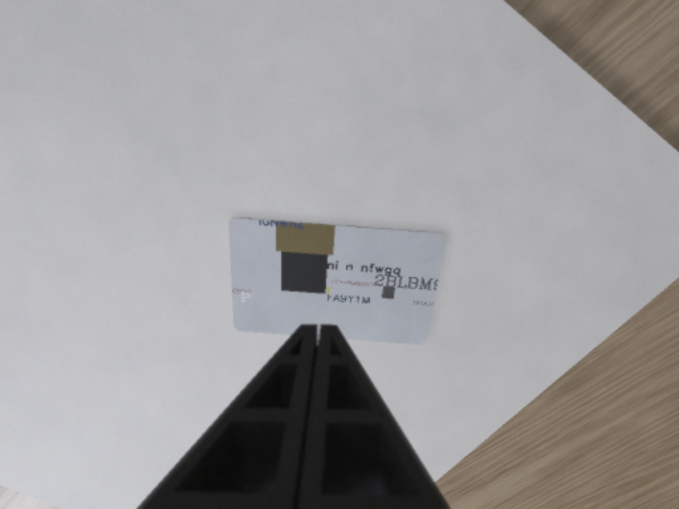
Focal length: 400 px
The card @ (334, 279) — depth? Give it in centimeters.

16.8cm

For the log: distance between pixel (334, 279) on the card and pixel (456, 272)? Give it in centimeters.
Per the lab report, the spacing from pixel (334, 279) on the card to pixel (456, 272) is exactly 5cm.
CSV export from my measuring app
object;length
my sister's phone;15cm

5cm

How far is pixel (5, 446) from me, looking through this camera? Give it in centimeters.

21.7cm

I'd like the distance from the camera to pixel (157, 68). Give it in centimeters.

13.6cm

